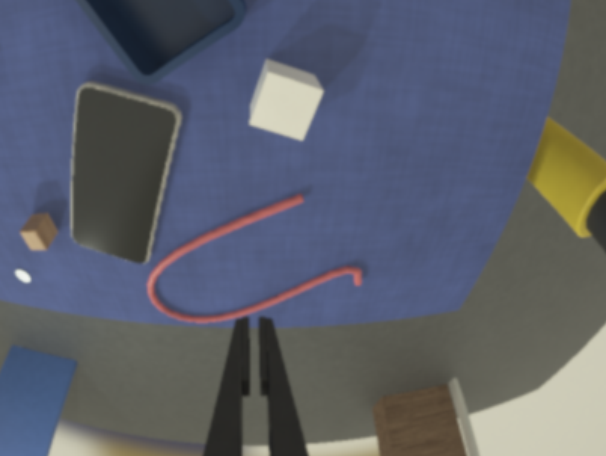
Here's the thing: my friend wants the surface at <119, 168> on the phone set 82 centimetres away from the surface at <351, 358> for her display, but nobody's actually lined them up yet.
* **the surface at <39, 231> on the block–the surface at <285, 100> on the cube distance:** 23 centimetres
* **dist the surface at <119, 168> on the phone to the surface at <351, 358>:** 225 centimetres
